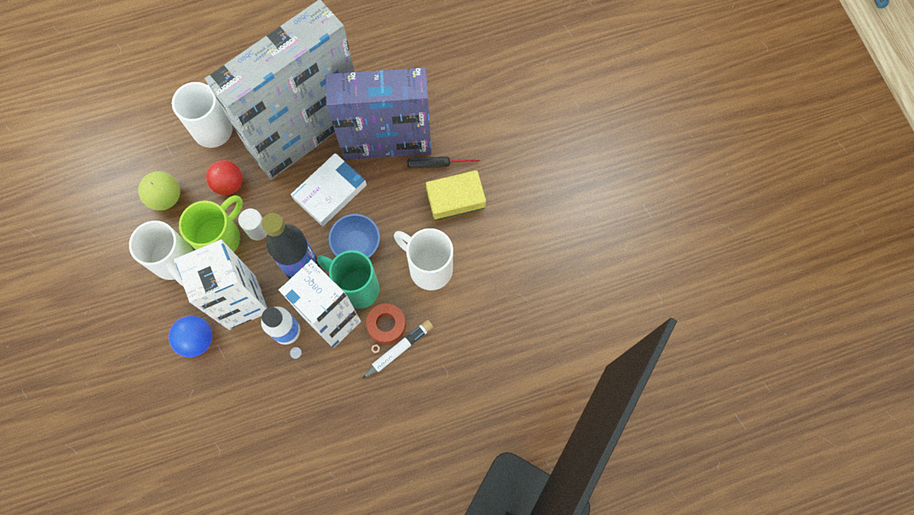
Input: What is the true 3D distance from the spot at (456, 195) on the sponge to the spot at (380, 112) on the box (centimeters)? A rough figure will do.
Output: Approx. 20 centimetres.
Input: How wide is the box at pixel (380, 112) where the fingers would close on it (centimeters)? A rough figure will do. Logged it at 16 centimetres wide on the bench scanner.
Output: 16 centimetres.
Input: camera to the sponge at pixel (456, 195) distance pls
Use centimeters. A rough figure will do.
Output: Approx. 134 centimetres.
